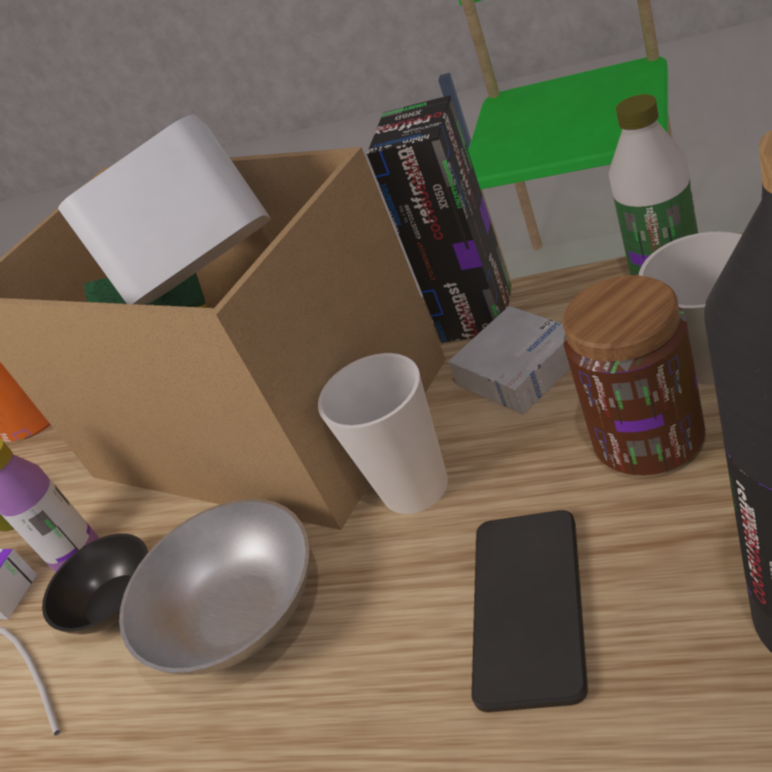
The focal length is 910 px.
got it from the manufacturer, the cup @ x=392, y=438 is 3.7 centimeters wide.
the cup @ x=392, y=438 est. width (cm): 3.7
